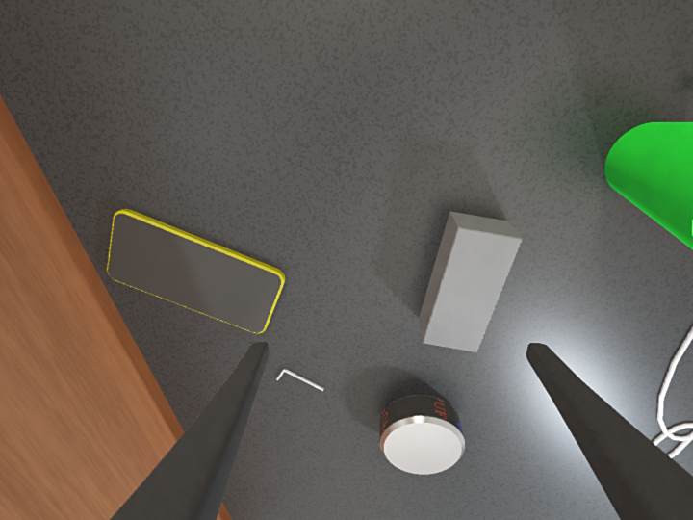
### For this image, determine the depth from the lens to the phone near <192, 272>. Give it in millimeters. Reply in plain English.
I'd estimate 334 millimetres.

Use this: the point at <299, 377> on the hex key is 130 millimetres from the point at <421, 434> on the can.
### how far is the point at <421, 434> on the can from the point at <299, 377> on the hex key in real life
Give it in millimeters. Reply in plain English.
I get 130 millimetres.

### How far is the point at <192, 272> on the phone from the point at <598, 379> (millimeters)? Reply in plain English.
Straight line: 388 millimetres.

